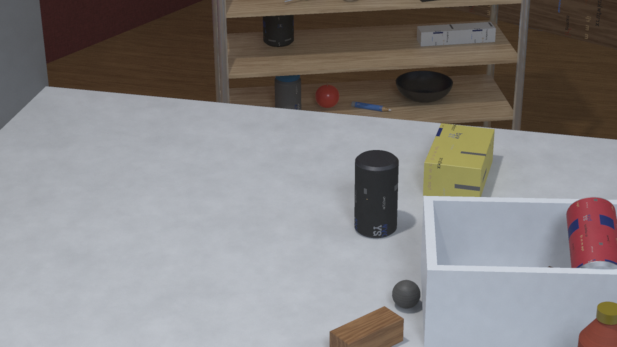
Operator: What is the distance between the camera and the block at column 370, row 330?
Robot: 1.67 m.
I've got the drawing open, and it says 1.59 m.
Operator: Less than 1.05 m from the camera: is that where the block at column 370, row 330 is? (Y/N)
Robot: N.
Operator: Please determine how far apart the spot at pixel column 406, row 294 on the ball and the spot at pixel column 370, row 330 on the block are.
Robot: 0.11 m.
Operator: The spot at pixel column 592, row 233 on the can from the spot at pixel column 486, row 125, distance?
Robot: 1.64 m.
